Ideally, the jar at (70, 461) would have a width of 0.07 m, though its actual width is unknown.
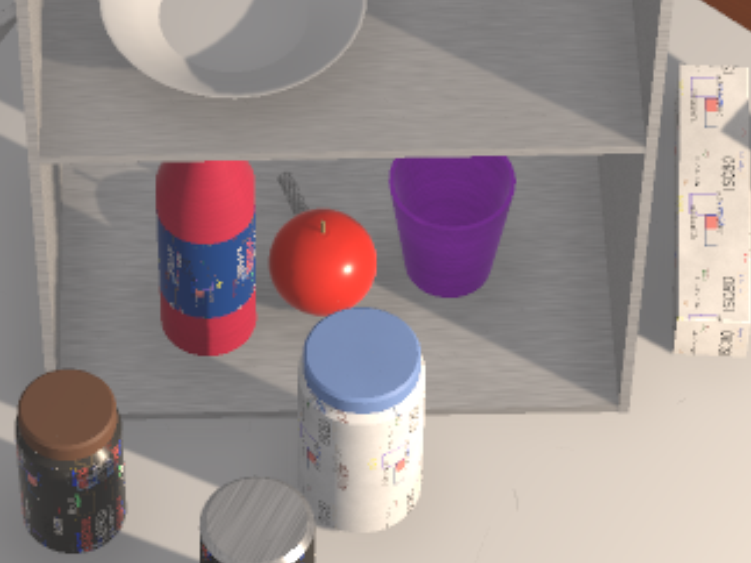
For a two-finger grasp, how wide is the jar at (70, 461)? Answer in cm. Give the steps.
Depth ≈ 249.1 cm
Edge pixels: (19, 464), (121, 458)
Apparent span = √((121 − 19)² + (464 − 458)²) = 102 px
Focal length ≈ 4230 px
Real span = depth × apparent span ÷ focal length = 249.1 × 102 ÷ 4230 = 6.0 cm
